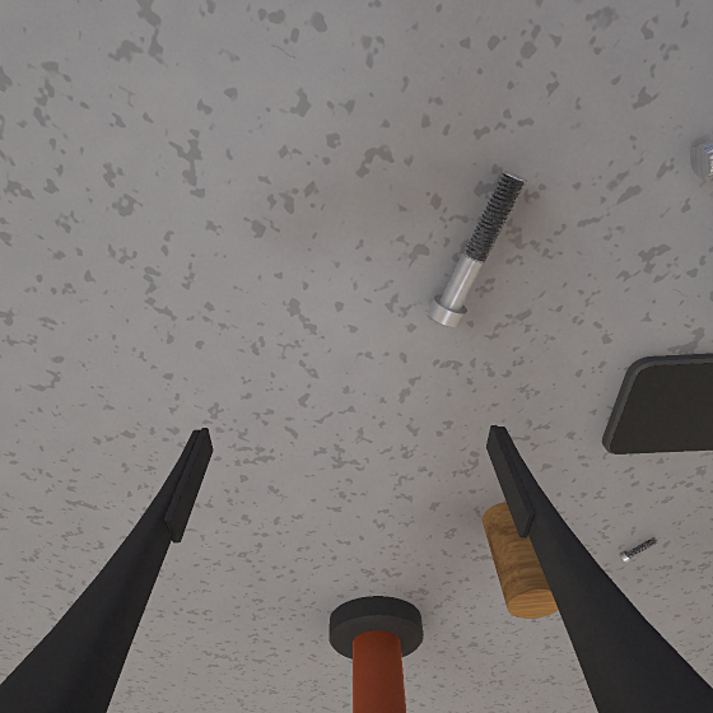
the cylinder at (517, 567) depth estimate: 29.3 cm.
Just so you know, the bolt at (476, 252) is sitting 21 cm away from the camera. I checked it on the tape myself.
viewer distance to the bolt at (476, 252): 21 cm.
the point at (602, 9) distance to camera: 17 cm.
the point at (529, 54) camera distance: 17.7 cm.
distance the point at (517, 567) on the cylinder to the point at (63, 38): 36.8 cm.
